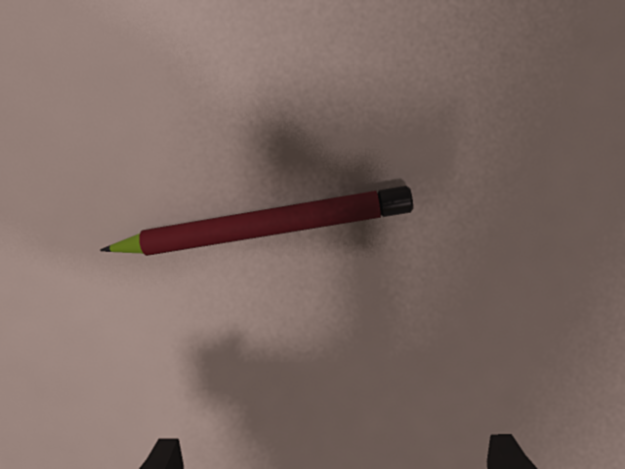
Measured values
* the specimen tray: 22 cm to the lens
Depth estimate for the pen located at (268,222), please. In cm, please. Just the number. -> 16.4
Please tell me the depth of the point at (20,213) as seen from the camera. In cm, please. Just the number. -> 17.4
